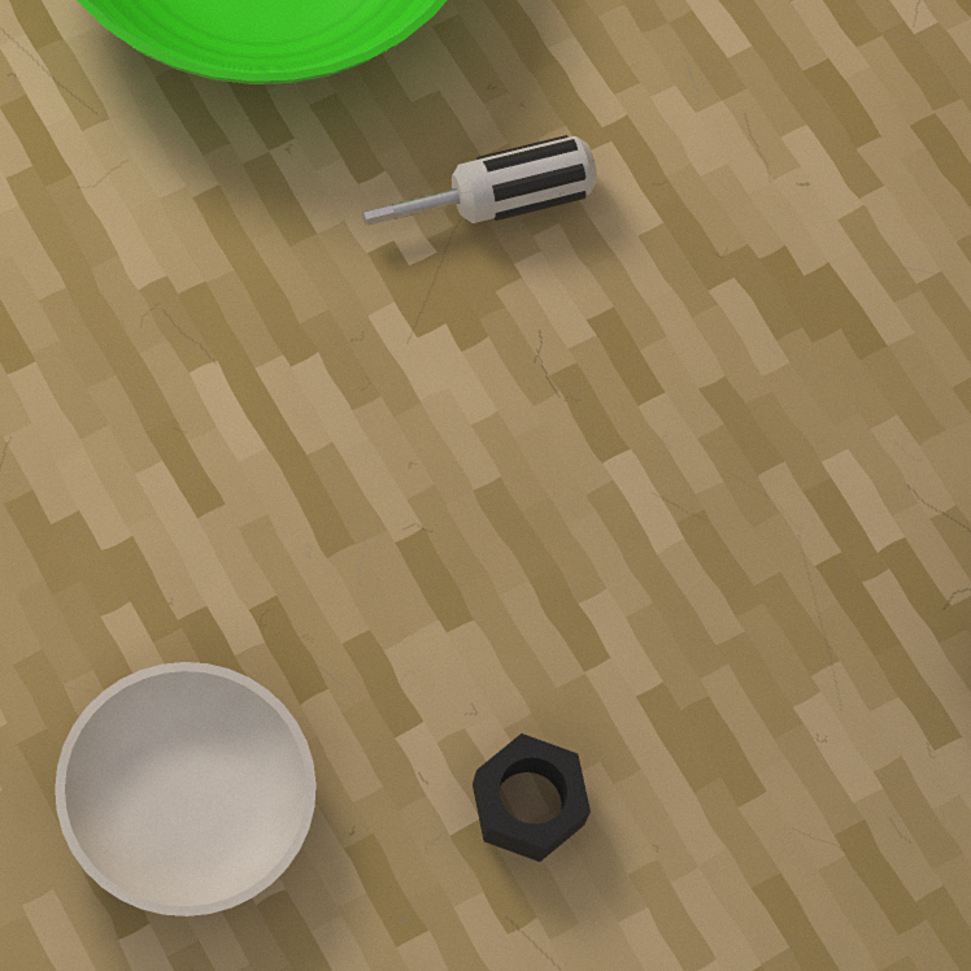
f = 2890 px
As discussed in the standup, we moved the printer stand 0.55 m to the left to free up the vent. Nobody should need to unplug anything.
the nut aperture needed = 0.037 m
